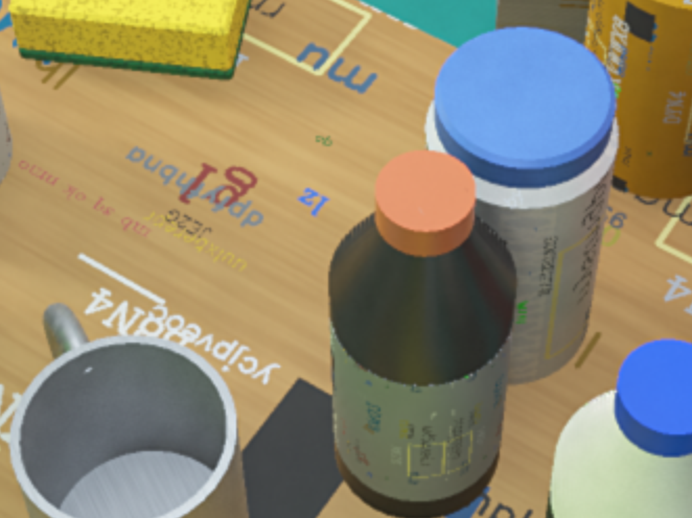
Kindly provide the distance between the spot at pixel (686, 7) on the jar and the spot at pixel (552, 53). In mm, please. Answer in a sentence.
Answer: Measured point to point, the spot at pixel (686, 7) on the jar and the spot at pixel (552, 53) are 65 millimeters apart.
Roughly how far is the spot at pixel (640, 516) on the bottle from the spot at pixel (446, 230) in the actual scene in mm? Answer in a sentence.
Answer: The direct distance between the spot at pixel (640, 516) on the bottle and the spot at pixel (446, 230) works out to 99 millimeters.
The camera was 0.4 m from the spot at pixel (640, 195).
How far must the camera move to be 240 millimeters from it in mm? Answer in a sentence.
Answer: That would be 160 millimeters.
